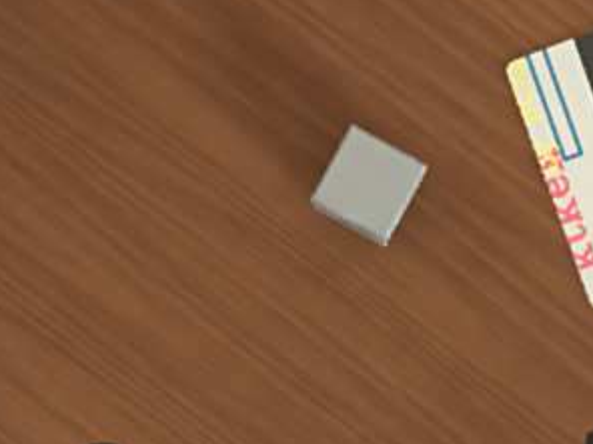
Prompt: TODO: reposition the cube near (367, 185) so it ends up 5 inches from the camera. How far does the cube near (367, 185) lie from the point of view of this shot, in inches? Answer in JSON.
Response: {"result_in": 9}

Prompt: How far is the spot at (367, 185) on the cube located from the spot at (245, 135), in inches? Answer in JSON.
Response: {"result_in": 2}

